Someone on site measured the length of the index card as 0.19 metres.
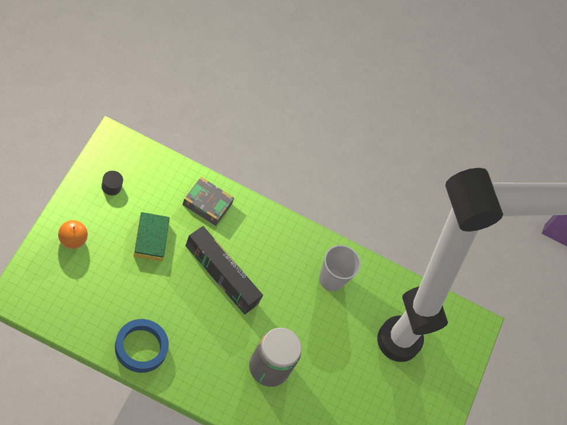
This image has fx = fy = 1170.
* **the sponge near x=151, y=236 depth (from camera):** 2.43 metres
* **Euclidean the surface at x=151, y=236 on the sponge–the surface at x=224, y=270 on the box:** 0.17 metres
